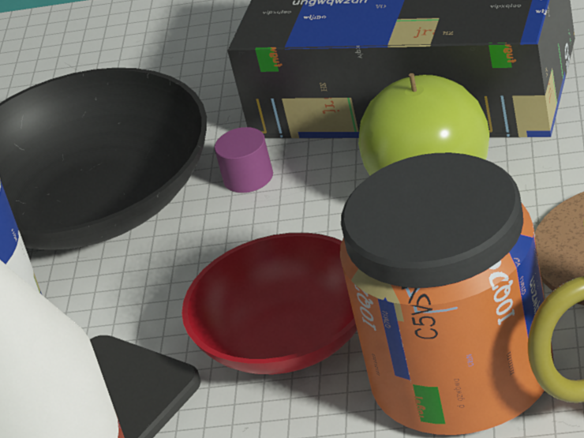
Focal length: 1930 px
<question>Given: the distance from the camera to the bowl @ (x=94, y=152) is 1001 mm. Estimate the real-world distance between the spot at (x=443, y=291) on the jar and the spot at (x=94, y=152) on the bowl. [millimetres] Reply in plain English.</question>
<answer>It comes to 308 mm.</answer>
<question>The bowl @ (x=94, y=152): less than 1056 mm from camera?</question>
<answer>Yes</answer>
